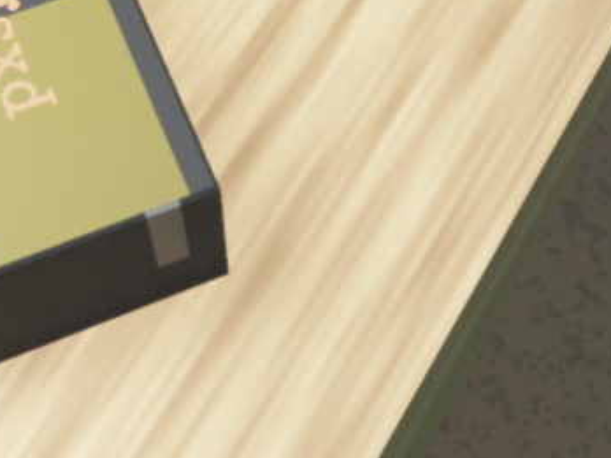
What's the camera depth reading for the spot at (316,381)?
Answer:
Around 8.7 inches
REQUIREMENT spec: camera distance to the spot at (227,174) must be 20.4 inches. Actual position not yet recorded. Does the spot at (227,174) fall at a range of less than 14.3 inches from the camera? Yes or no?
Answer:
Yes
